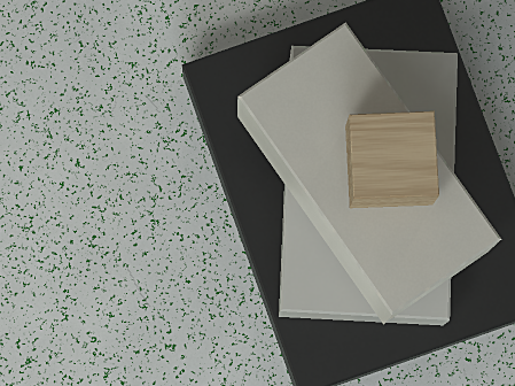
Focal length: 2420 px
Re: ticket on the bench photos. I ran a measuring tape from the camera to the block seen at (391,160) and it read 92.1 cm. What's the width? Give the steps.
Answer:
Depth = 92.1 cm (as stated)
Edges: (348, 161), (436, 157)
Span in the image = sqrt((436 - 348)**2 + (161 - 157)**2) = 88 px
Actual span = depth * span in the image / focal length = 92.1 * 88 / 2420 = 3.3 cm
